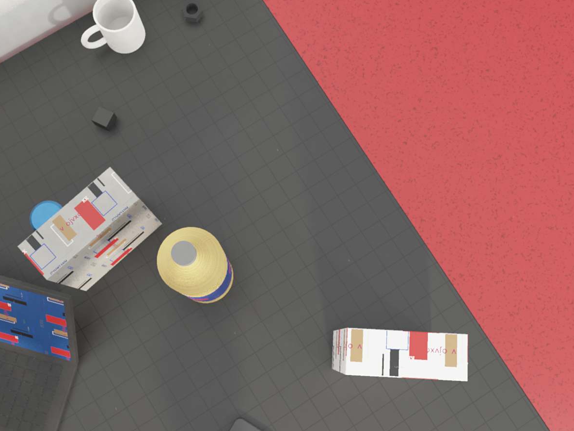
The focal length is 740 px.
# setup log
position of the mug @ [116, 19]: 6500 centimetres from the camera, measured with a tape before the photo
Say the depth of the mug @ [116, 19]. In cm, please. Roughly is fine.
About 128 centimetres, going by the photo. Is 6500 centimetres a typo?
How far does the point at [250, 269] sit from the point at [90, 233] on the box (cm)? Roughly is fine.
30 centimetres.
